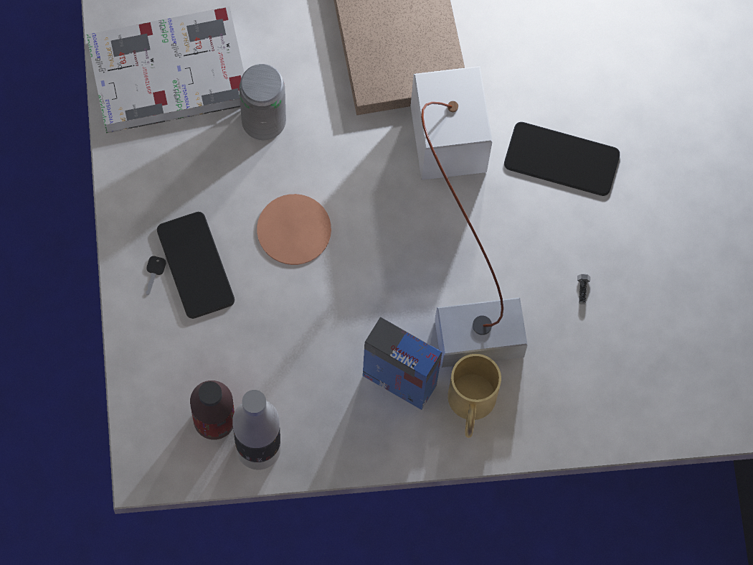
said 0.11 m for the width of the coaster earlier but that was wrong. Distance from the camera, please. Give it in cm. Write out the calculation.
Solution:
Actual span ≈ 10.1 cm
Edges: (257, 229), (330, 229)
Span in pixels = 330 - 257 = 73 px
Focal length ≈ 2430 px
Distance from the camera = focal length × actual span / span in pixels = 2430 × 10.1 / 73 = 336.2 cm
